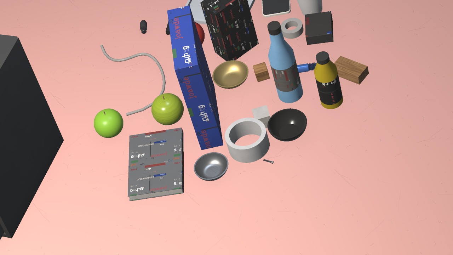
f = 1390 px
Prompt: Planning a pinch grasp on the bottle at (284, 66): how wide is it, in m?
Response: 0.06 m

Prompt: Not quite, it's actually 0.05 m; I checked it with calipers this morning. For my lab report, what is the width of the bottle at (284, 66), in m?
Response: 0.05 m

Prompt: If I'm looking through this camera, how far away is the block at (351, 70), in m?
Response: 2.85 m

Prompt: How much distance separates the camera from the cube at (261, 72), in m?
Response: 2.89 m

